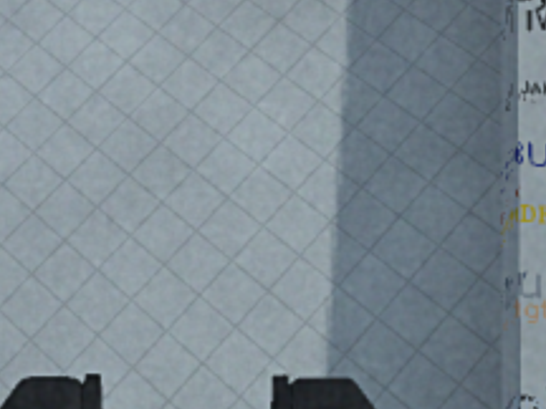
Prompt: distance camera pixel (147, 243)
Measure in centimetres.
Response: 26.1 centimeters

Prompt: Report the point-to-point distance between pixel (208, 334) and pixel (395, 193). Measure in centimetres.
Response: 5.5 centimeters

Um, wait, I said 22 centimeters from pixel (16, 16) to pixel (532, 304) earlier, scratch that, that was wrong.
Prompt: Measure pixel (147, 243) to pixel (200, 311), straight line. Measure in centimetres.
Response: 2.1 centimeters

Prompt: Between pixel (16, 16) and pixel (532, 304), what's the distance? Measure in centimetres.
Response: 14.8 centimeters

